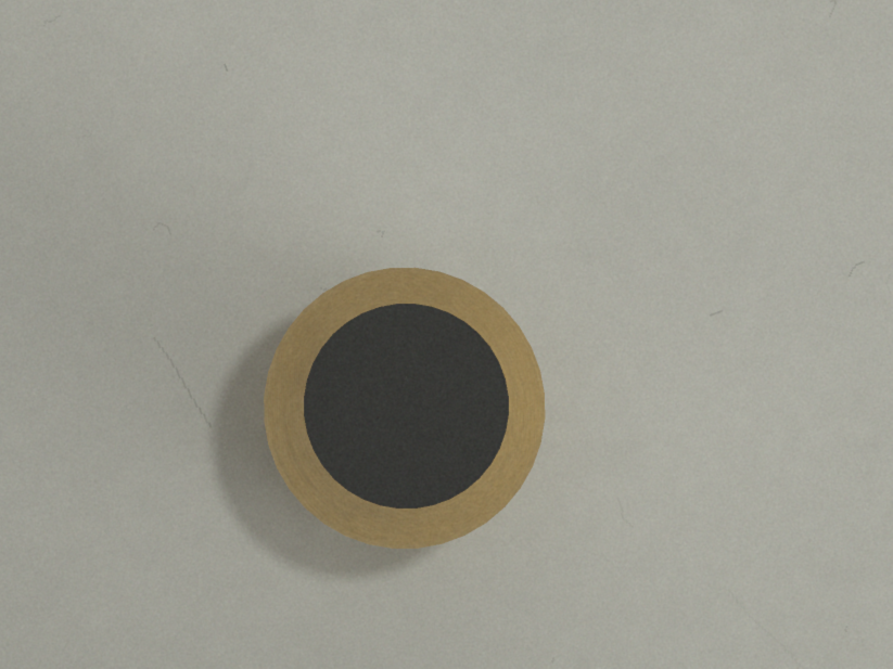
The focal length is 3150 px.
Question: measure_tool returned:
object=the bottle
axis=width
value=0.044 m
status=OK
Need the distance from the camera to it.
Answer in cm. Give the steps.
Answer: True size = 4.4 cm, as given
Edges: (264, 408), (544, 408)
Size in the image = 544 - 264 = 280 px
Distance = focal length * true size / size in the image = 3150 * 4.4 / 280 = 49.5 cm
